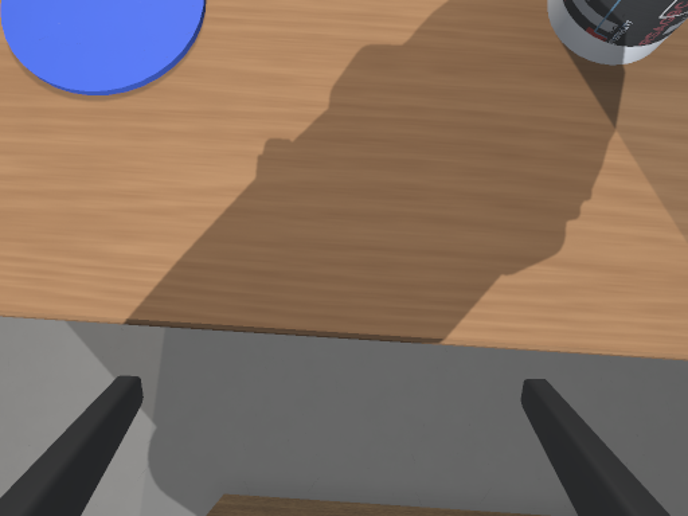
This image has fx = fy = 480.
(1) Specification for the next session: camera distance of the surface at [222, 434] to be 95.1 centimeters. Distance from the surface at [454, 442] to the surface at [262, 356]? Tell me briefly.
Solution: 48 centimeters or so.
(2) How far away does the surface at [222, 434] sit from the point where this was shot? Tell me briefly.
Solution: Looks like 107.9 centimeters.
